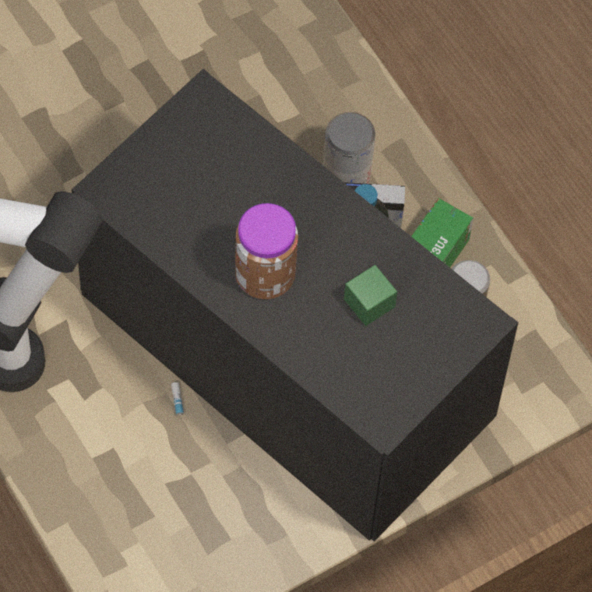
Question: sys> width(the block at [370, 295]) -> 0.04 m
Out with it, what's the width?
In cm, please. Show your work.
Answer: Actual size = 4.0 cm (from the question)
So the width is 4.0 cm.
